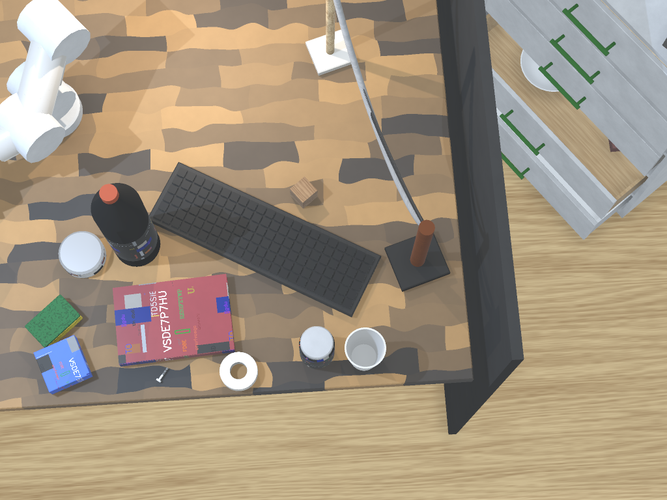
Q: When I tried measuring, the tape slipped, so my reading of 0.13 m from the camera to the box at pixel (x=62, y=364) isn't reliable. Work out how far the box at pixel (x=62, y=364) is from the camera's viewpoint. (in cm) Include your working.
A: True span: about 8.2 cm
Opposite edges: (41, 374), (83, 355)
Apparent span = sqrt((83 - 41)^2 + (374 - 355)^2) = 46 px
Focal length: about 1170 px
Distance = focal length * true span / apparent span = 1170 * 8.2 / 46 = 208.6 cm
